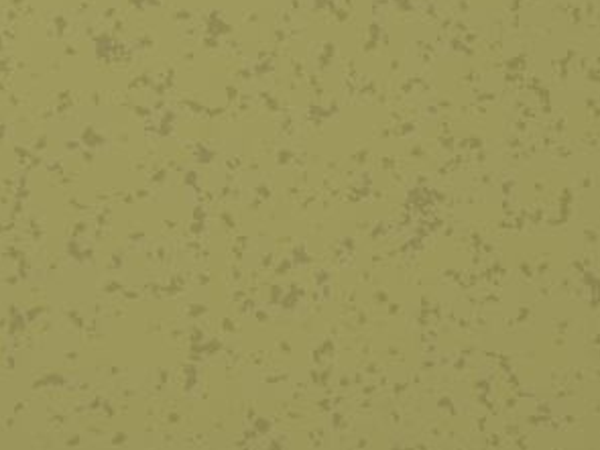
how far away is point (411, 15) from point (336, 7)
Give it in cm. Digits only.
1

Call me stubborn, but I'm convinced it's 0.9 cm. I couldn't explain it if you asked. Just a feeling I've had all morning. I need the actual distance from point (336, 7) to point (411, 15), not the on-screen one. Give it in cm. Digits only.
1

